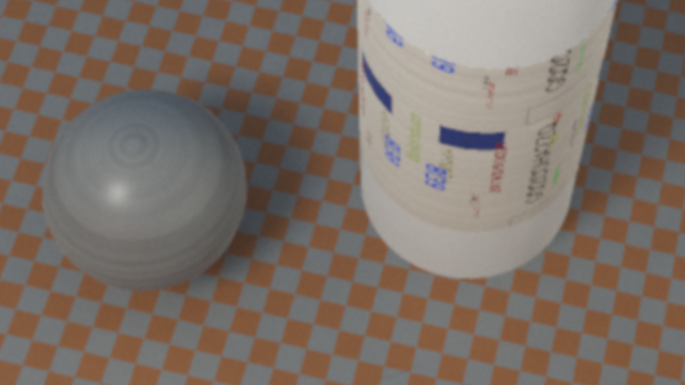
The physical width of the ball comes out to 6.5 cm.
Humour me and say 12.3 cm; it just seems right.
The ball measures 6.5 cm across.
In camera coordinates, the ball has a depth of 53.6 cm.
